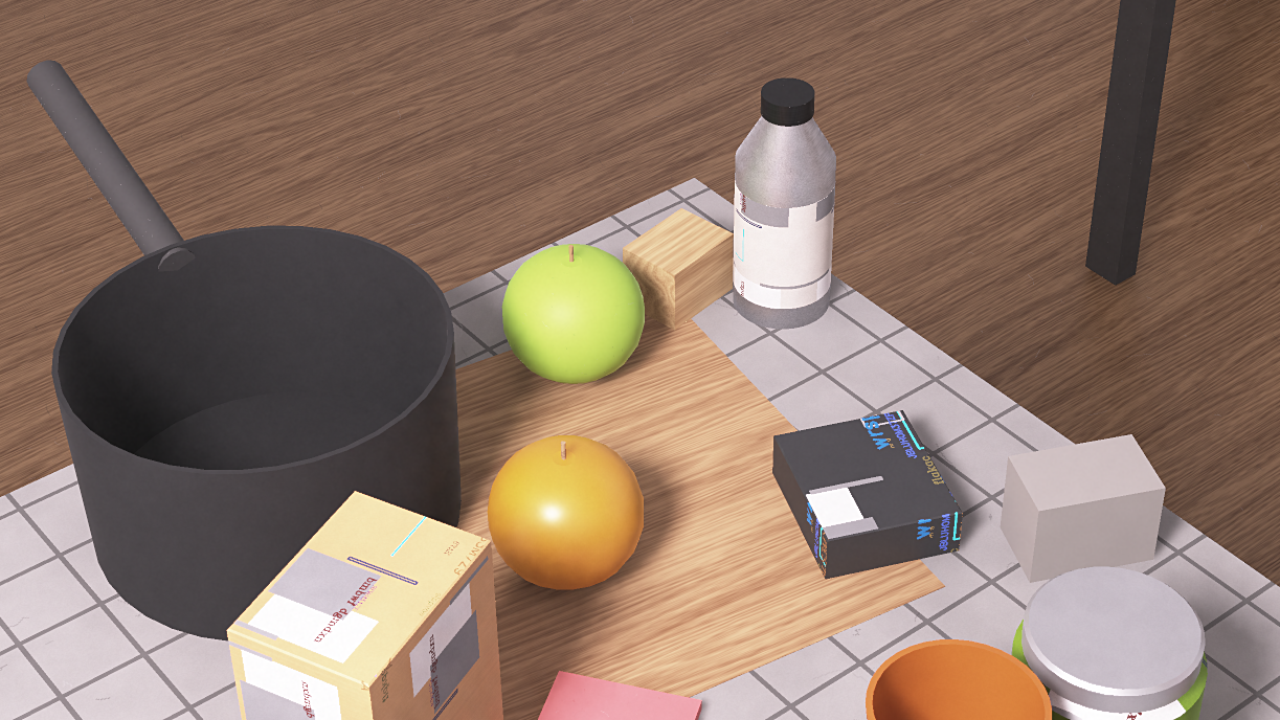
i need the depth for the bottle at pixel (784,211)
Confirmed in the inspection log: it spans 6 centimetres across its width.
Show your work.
True size = 6.0 cm (given)
Endpoints: (735, 202), (833, 204)
Size in the image = √((833 - 735)² + (204 - 202)²) = 98 px
Focal length ≈ 2340 px
Depth = focal length · true size / size in the image = 2340 · 6.0 / 98 = 143.3 cm
